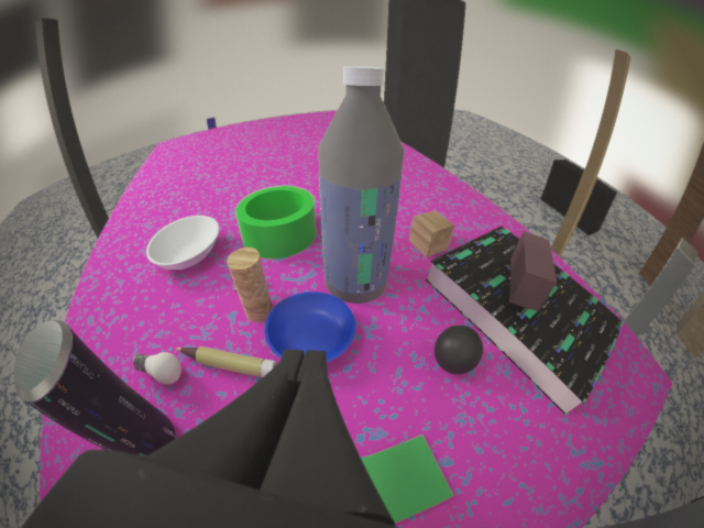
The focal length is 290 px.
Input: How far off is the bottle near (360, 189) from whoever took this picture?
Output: Roughly 20.6 cm.
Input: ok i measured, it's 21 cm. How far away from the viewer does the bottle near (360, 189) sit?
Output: Based on your figure, 21 cm.
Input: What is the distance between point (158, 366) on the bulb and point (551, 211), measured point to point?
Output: It comes to 267 cm.
